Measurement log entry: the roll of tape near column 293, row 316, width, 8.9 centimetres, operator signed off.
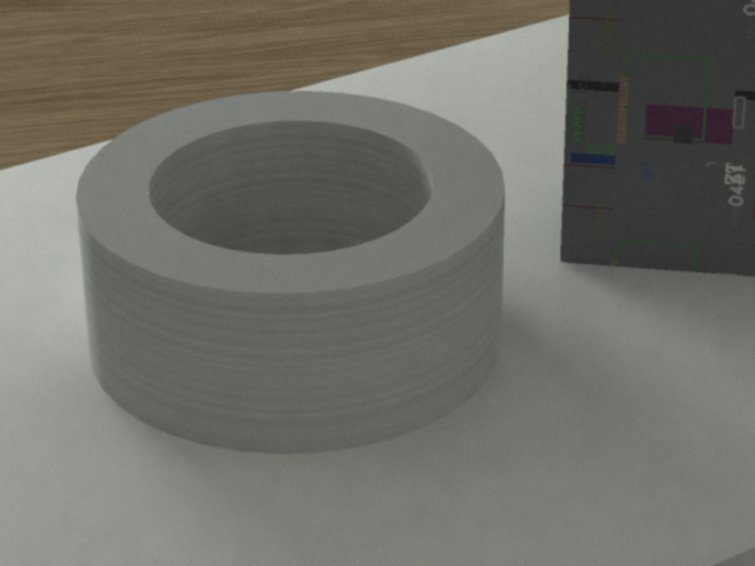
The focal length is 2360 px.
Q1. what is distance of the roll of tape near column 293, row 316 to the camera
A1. 46.8 centimetres

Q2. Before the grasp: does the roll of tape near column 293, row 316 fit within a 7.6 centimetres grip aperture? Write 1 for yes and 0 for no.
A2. 0

